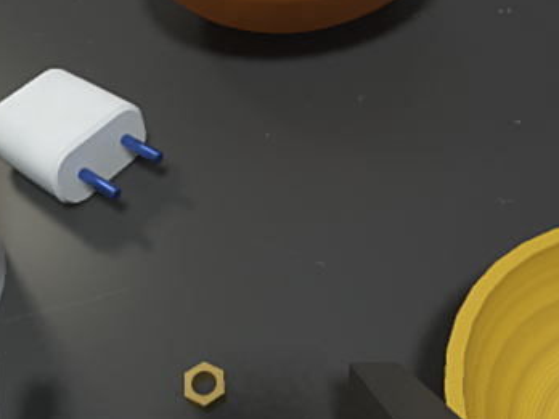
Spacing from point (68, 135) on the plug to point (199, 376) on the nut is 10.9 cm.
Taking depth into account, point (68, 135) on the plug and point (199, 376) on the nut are 10.9 cm apart.
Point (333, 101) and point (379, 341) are 12 cm apart.
